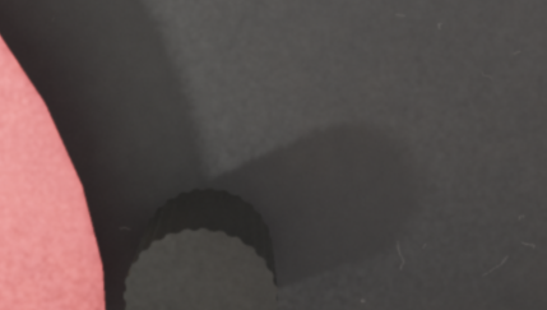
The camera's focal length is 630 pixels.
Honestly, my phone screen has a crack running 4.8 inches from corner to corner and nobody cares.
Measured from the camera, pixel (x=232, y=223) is 6.1 inches away.
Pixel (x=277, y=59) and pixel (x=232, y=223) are 1.8 inches apart.
